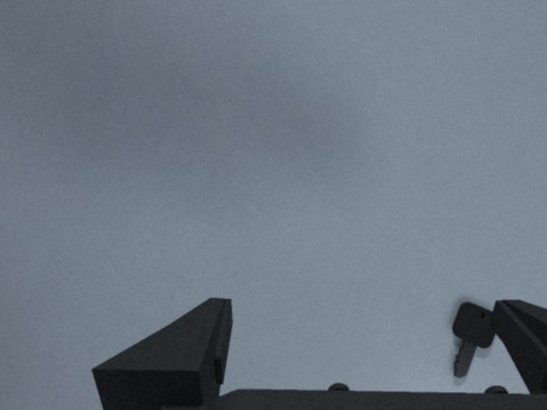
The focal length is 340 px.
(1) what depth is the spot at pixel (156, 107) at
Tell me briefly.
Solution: Depth: 20.3 cm.
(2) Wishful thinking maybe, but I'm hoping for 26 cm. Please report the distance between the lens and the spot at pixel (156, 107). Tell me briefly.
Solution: 20.3 cm.
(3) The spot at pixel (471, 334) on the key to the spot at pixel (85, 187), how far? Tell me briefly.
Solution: Roughly 23.4 cm in a straight line.
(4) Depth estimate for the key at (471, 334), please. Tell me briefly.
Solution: 18.8 cm.
